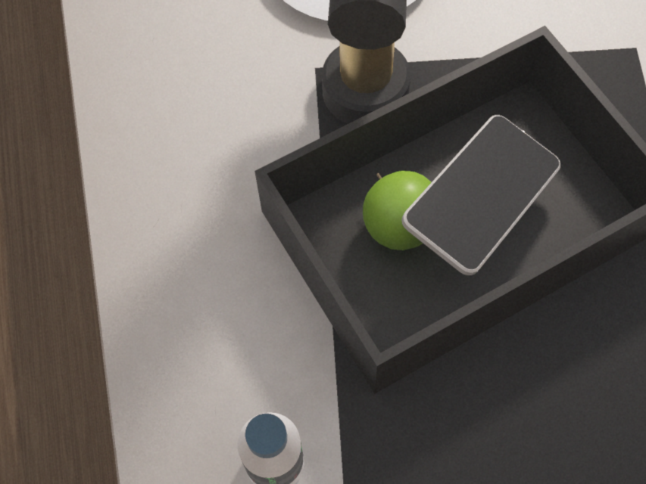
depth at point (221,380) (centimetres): 80
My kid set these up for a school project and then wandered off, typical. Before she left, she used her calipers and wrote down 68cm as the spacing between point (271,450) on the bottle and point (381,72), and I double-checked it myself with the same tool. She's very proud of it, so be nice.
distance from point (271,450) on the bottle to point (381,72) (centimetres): 68
